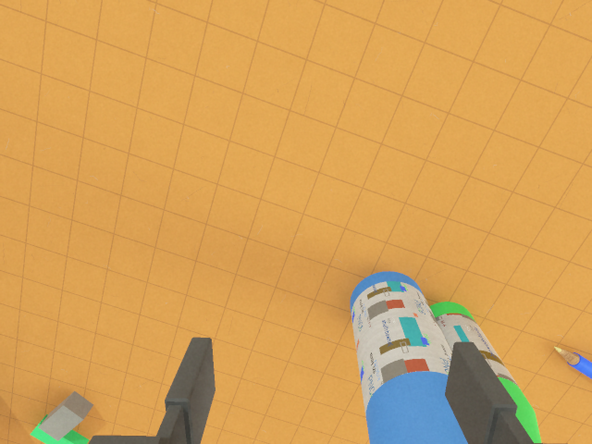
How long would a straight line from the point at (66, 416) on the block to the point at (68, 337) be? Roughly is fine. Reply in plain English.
Measured in 3D, the distance from the point at (66, 416) on the block to the point at (68, 337) is 0.07 meters.
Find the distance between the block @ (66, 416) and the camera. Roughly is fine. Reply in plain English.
Along the camera's viewing axis, the block @ (66, 416) is 0.33 meters out.
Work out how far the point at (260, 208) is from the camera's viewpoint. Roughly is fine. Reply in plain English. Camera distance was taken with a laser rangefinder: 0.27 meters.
The distance between the lens and the point at (260, 208) is 0.27 meters.
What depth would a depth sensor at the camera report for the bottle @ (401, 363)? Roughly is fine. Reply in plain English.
Seen from the camera, the bottle @ (401, 363) lies at a depth of 0.19 meters.
